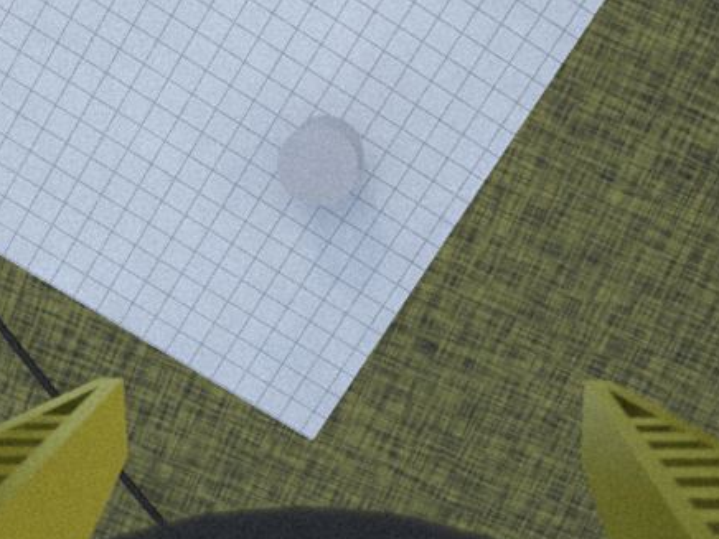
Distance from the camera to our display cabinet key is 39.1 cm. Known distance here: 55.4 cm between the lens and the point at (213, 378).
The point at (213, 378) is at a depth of 55.4 cm.
